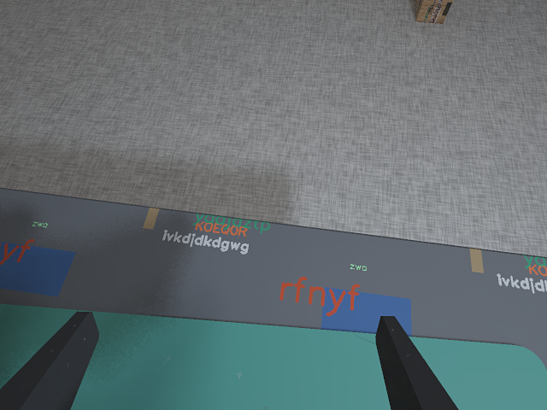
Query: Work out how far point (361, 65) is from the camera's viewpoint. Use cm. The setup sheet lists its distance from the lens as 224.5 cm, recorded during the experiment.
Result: 224.5 cm
